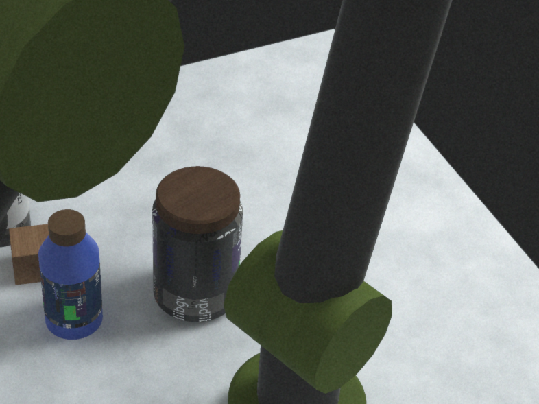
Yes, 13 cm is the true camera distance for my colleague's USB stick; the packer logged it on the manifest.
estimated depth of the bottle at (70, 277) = 99.3 cm.
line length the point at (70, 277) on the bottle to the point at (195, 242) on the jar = 10.6 cm.
